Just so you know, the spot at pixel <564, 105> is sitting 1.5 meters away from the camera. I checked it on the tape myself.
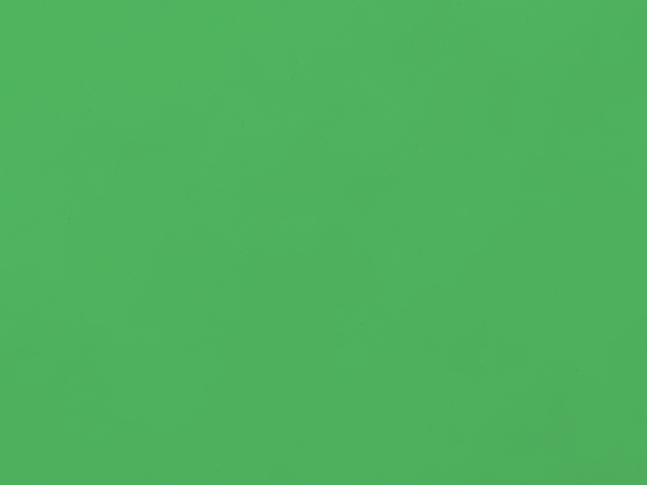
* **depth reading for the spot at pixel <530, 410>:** 1.6 meters
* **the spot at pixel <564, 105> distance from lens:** 1.5 meters
